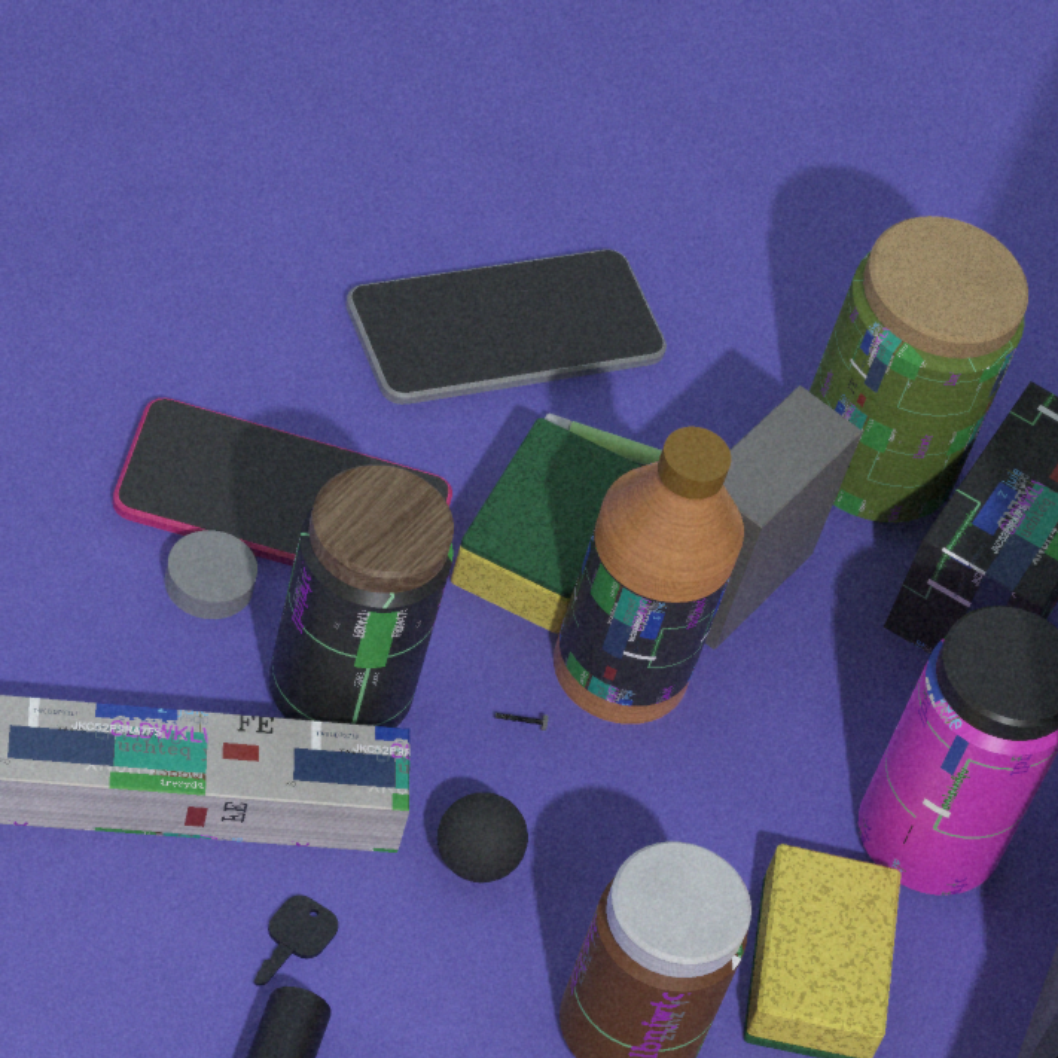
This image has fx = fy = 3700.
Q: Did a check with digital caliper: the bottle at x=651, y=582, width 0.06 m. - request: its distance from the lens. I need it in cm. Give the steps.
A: Actual size = 6.0 cm (your figure)
Edge pixels: (586, 551), (720, 596)
Size in the image = sqrt((720 - 586)^2 + (596 - 551)^2) = 141 px
Distance from the camera = focal length * actual size / size in the image = 3700 * 6.0 / 141 = 157.4 cm
